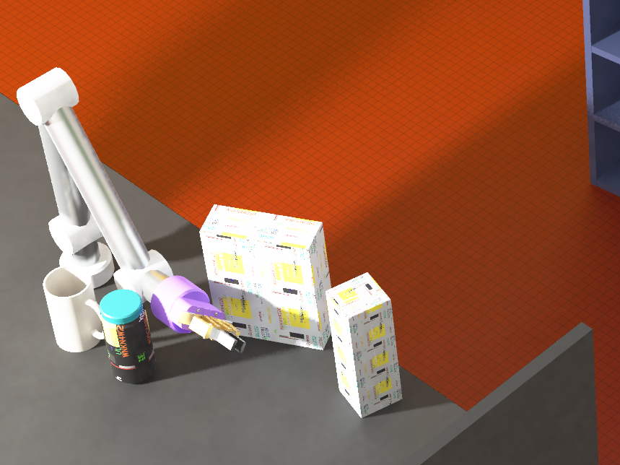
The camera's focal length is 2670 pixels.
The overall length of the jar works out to 0.15m.
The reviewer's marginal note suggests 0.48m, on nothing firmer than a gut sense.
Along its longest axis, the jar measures 0.15m.
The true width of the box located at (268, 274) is 0.18m.
